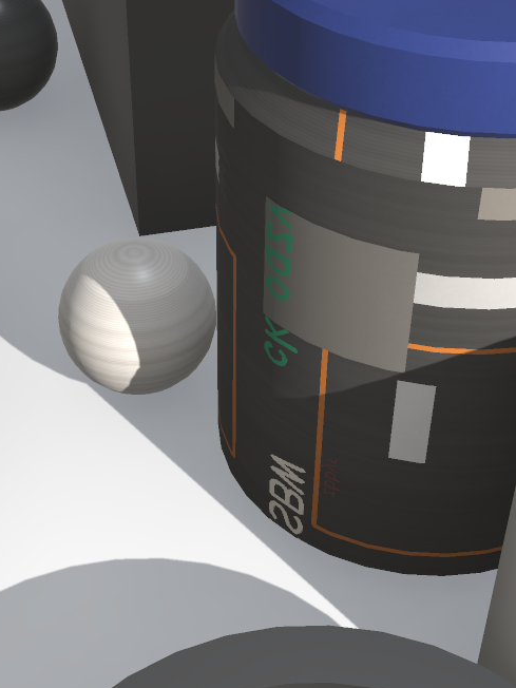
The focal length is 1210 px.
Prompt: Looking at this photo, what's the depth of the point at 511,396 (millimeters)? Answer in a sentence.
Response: The z-distance from the camera to the point at 511,396 is 199 millimetres.

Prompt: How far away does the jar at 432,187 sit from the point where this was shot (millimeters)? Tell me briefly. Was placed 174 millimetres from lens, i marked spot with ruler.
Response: The depth at the jar at 432,187 is 174 millimetres.

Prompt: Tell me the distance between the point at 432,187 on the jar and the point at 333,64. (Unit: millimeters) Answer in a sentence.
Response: A string stretched from the point at 432,187 on the jar to the point at 333,64 would measure 22 millimetres.

